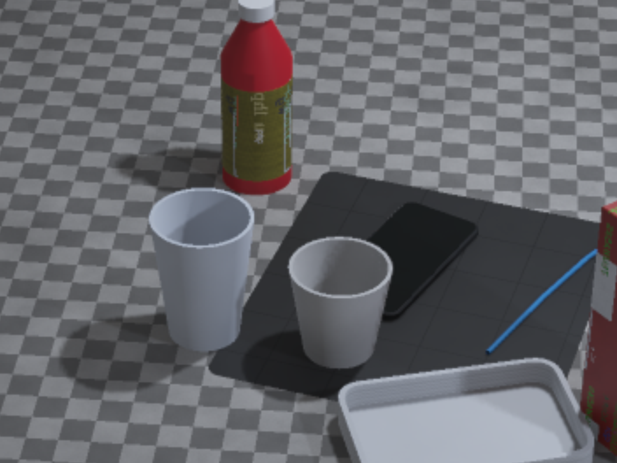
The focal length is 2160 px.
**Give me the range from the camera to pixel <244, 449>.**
Along the camera's viewing axis, pixel <244, 449> is 5.3 feet out.

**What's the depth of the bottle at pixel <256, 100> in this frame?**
The z-distance from the camera to the bottle at pixel <256, 100> is 6 feet.

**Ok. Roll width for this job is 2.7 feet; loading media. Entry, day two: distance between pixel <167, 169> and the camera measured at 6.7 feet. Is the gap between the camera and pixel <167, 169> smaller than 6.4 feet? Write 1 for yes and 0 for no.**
0

